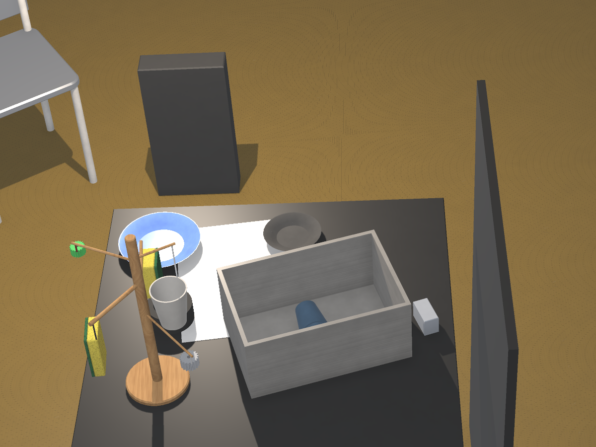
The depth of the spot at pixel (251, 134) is 5.4 m.
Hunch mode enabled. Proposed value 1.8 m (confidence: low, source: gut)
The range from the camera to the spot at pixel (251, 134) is 5.4 m.
